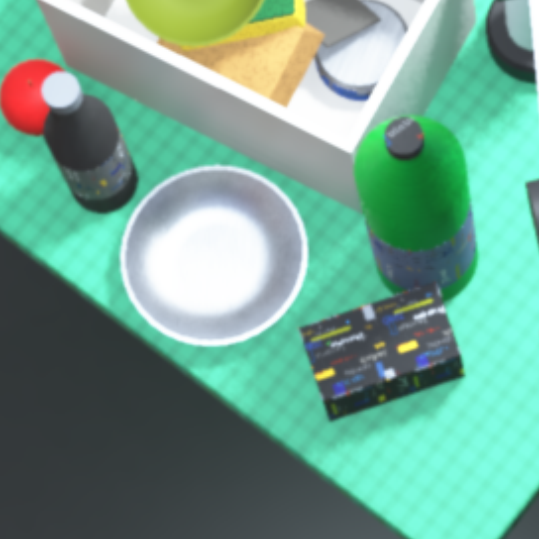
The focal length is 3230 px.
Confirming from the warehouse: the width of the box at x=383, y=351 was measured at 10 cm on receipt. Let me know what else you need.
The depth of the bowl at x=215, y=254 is 346 cm.
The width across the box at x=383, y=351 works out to 10 cm.
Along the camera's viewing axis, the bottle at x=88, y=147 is 331 cm out.
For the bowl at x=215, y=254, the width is 19 cm.
